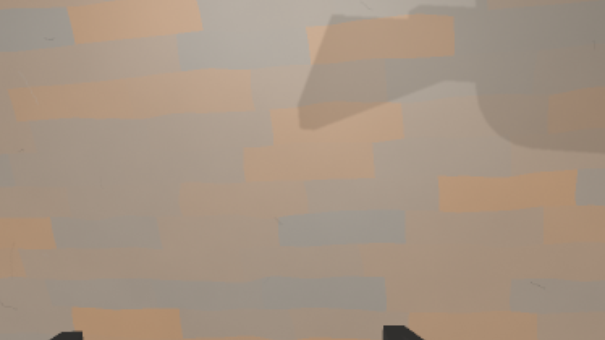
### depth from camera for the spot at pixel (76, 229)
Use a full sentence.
Measured from the camera, the spot at pixel (76, 229) is 297 millimetres away.

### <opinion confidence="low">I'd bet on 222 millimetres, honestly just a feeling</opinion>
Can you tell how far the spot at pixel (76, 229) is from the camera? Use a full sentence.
The spot at pixel (76, 229) has a depth from the camera of 297 millimetres.

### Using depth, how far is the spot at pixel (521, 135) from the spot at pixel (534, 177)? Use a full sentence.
Going straight from the spot at pixel (521, 135) to the spot at pixel (534, 177) covers 16 millimetres.

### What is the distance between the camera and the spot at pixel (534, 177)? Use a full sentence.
The range from the camera to the spot at pixel (534, 177) is 261 millimetres.

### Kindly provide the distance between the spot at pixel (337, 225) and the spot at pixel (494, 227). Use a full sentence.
Taking depth into account, the spot at pixel (337, 225) and the spot at pixel (494, 227) are 56 millimetres apart.

